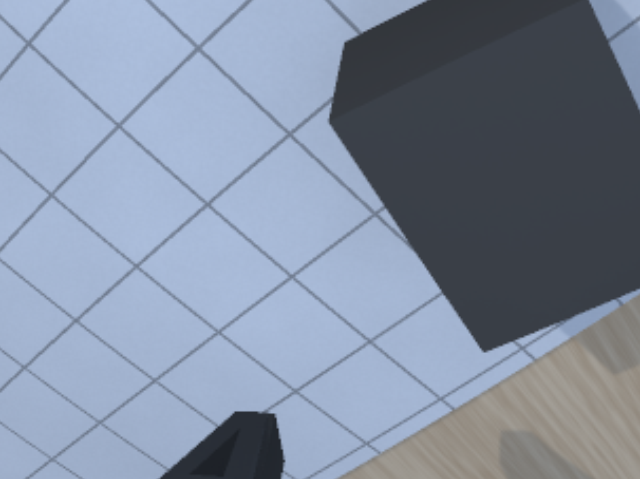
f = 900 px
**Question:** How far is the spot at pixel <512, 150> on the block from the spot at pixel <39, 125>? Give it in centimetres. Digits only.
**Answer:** 8

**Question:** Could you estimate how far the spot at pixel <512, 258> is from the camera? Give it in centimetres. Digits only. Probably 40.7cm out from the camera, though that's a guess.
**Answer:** 12.2

